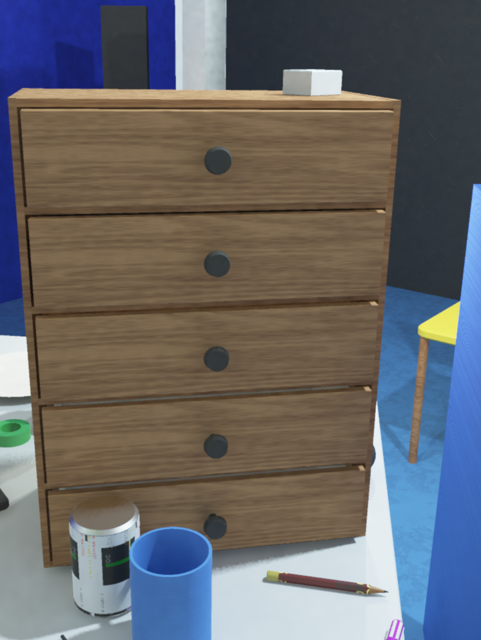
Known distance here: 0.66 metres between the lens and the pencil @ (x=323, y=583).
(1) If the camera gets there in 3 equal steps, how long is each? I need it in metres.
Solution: 0.22
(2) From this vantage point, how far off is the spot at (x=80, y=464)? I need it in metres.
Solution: 0.647
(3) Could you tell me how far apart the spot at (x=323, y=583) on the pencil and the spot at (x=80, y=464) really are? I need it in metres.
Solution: 0.228
